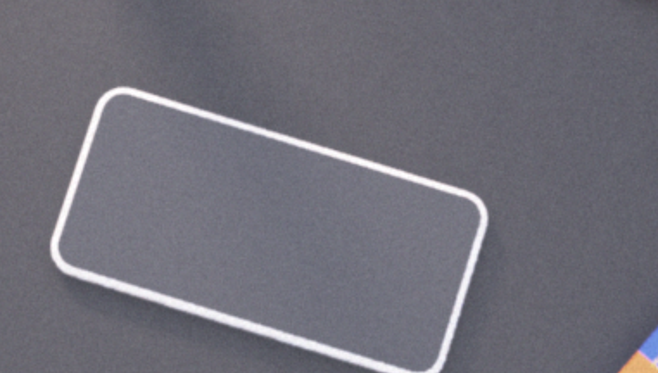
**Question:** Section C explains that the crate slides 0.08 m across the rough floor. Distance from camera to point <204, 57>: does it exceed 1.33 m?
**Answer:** Yes.

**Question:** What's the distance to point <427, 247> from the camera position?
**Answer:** 1.57 m.

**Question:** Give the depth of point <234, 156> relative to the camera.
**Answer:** 1.58 m.

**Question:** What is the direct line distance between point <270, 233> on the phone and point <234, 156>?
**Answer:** 0.03 m.

